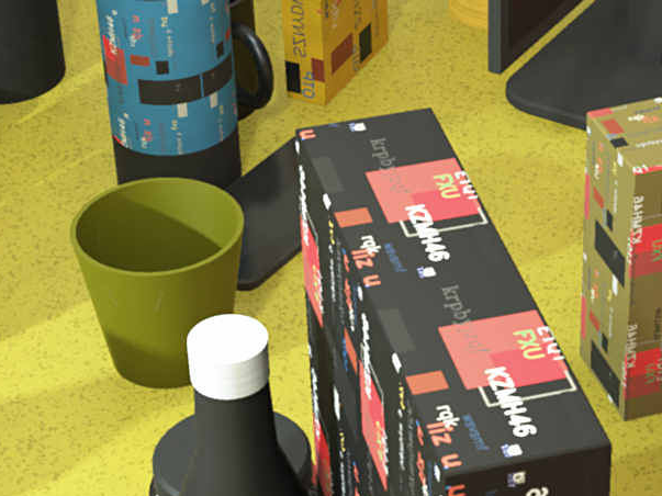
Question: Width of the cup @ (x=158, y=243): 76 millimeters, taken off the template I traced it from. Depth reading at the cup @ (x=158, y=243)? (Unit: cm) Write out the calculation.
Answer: Actual size ~ 7.6 cm (your figure)
Edges: (86, 283), (236, 283)
Apparent size = 236 - 86 = 150 px
Focal length ~ 2180 px
Depth = focal length * actual size / apparent size = 2180 * 7.6 / 150 = 110.5 cm
